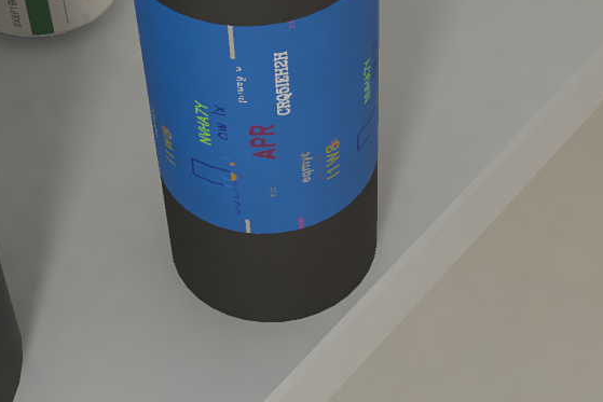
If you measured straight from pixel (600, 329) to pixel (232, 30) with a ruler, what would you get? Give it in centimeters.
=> 106
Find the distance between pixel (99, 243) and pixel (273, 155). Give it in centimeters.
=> 9.4
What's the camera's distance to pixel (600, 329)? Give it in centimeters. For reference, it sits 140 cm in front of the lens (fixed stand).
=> 140
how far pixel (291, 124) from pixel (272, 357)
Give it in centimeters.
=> 8.3
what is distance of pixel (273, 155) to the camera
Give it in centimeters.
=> 40.4
